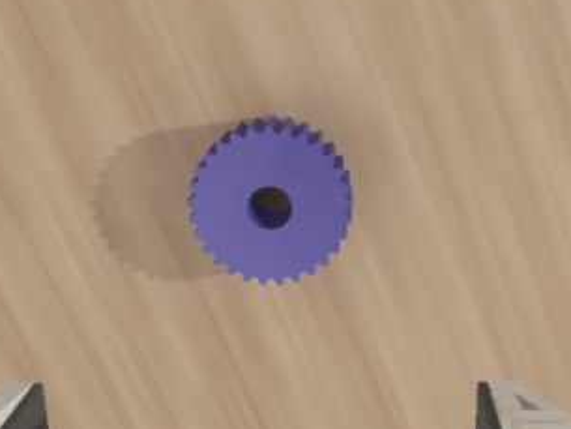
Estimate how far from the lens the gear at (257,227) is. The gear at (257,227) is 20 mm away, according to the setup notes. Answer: That 20 mm doesn't fit this picture. I'd estimate 20 cm.
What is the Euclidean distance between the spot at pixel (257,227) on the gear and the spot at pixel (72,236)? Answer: Estimated: 5 cm.
